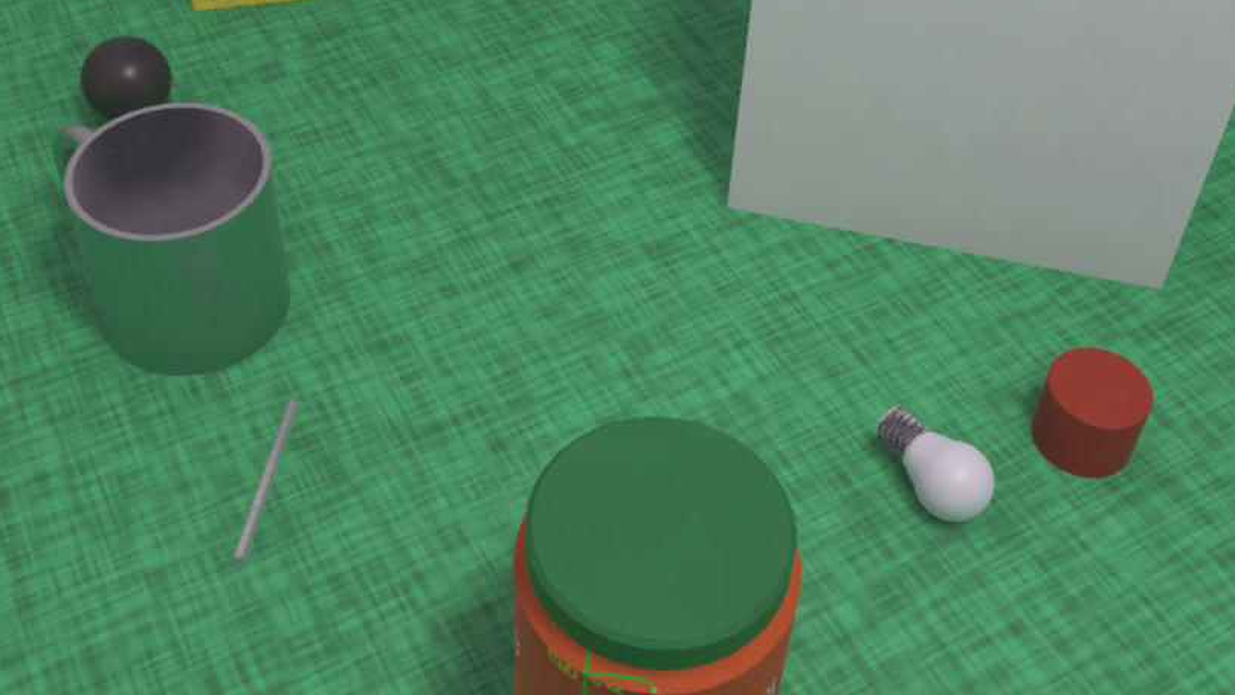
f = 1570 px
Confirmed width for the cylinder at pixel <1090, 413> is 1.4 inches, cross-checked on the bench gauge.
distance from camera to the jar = 15.7 inches.
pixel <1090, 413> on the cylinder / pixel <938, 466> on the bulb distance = 2.4 inches.
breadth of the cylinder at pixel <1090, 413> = 1.4 inches.
